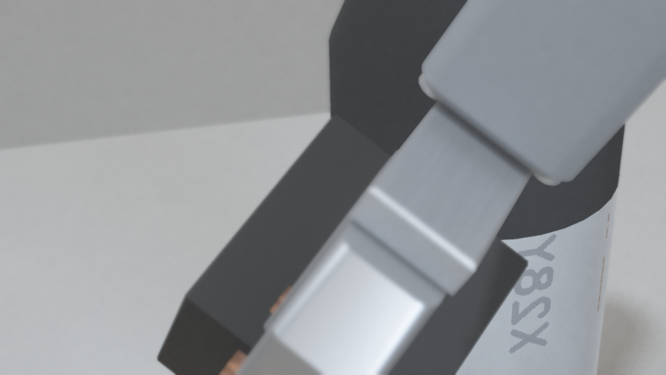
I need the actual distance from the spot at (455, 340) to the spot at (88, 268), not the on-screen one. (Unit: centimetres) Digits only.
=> 37.8
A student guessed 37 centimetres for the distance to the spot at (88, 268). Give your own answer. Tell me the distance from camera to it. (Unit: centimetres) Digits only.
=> 54.7
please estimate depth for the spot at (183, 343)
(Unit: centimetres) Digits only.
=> 20.4
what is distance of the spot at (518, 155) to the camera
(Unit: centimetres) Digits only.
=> 15.3
